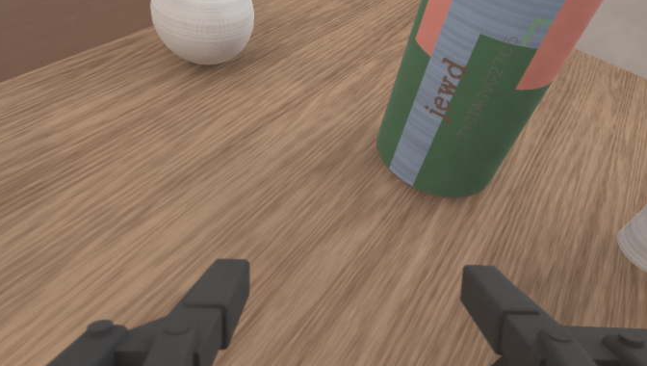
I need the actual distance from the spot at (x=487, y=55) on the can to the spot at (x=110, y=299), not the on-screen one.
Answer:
0.164 m
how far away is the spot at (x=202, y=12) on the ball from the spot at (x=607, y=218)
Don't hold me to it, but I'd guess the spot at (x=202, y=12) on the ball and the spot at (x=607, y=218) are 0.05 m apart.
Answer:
0.241 m
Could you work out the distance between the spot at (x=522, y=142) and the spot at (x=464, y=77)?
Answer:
0.119 m
